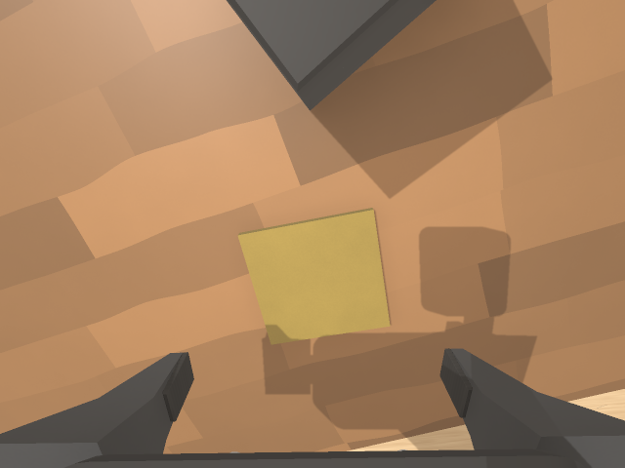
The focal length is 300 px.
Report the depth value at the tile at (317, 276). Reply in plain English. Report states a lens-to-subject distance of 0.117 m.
The camera is 0.117 m from the tile at (317, 276).
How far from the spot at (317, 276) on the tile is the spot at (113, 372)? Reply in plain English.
0.106 m
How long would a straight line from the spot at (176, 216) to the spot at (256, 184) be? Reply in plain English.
I get 0.033 m.
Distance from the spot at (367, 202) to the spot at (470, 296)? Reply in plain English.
It comes to 0.058 m.
